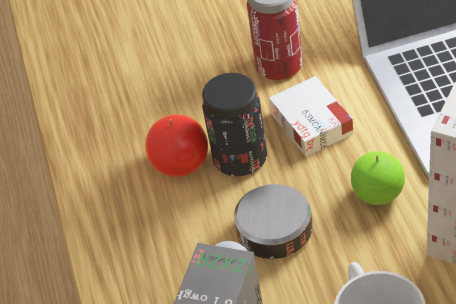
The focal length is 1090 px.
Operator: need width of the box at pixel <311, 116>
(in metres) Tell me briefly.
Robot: The box at pixel <311, 116>: about 0.071m.
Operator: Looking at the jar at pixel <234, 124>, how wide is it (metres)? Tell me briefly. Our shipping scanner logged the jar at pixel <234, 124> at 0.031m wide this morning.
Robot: 0.031m, as you mentioned.
